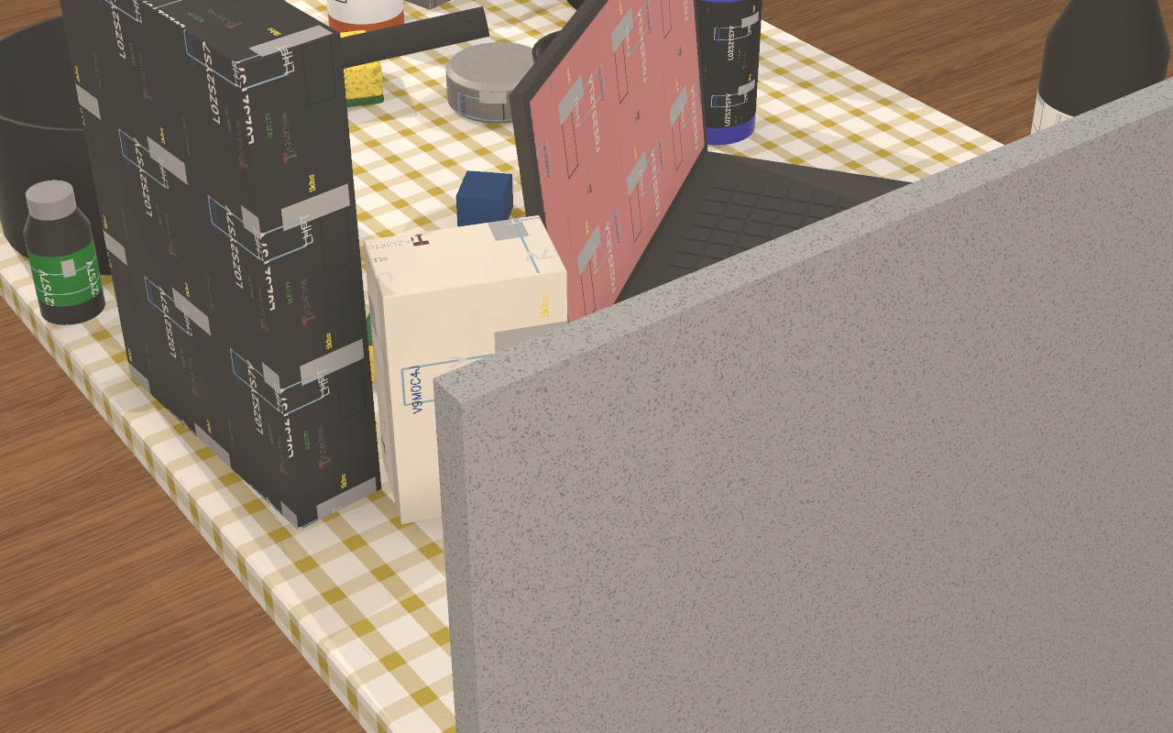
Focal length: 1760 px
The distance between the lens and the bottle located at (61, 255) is 115.1 cm.
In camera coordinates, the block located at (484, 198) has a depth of 126.3 cm.
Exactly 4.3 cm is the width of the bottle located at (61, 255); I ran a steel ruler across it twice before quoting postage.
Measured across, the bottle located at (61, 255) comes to 4.3 cm.
